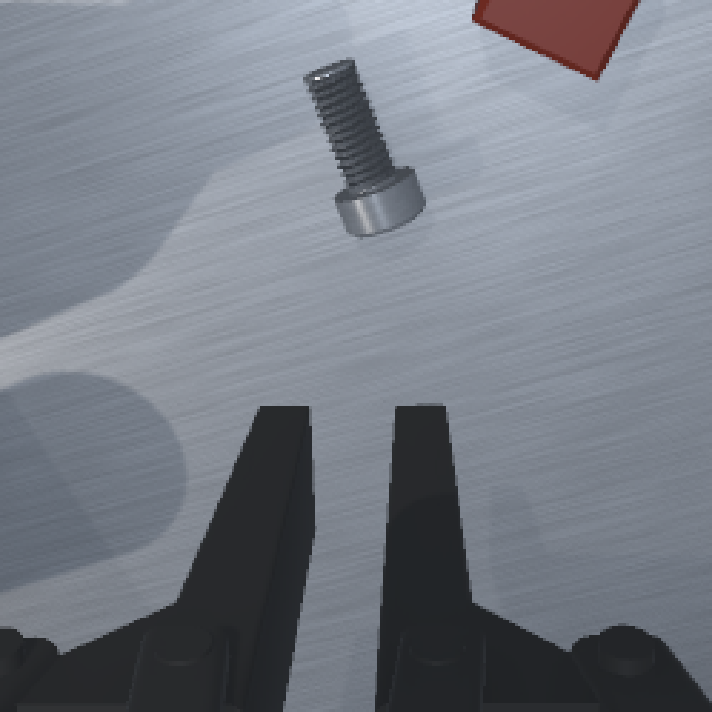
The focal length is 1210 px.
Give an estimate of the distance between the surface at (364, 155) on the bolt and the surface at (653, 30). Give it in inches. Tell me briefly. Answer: Looks like 2.2 in.
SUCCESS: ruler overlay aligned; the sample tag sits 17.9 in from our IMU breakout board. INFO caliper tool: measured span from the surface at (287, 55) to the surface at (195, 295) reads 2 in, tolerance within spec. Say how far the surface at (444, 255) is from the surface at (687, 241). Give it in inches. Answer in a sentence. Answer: I get 1.8 in.
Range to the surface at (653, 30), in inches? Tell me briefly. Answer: 8.2 in from the camera.
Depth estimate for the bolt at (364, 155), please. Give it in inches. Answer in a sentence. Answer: The depth is 8.3 in.
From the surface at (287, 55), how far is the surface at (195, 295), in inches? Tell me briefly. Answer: 2 in
